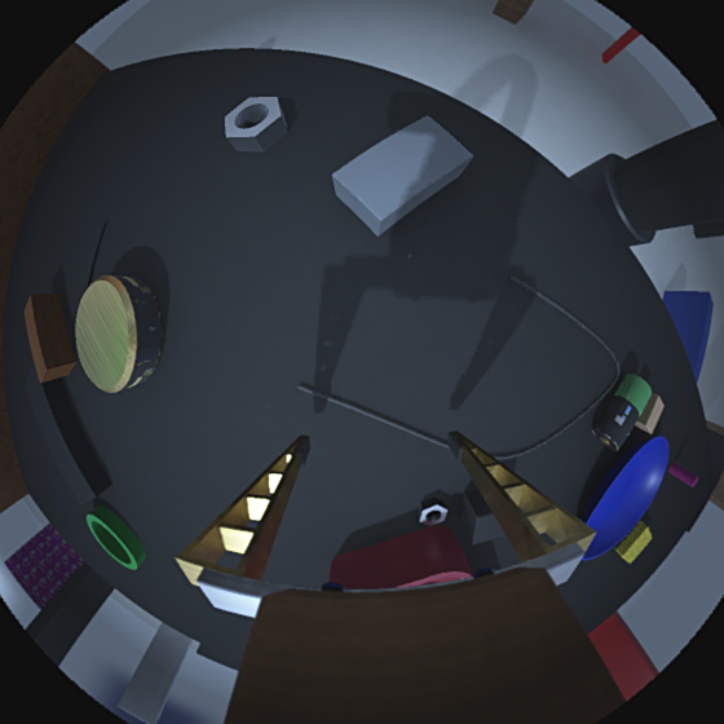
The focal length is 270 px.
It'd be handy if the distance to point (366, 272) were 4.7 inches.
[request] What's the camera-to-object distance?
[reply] Along the camera's viewing axis, point (366, 272) is 6 inches out.
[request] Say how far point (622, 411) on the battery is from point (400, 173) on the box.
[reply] Measured in 3D, the distance from point (622, 411) on the battery to point (400, 173) on the box is 9.4 inches.
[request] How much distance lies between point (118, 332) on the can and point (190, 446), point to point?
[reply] In the real scene, point (118, 332) on the can and point (190, 446) are separated by 4 inches, point to point.
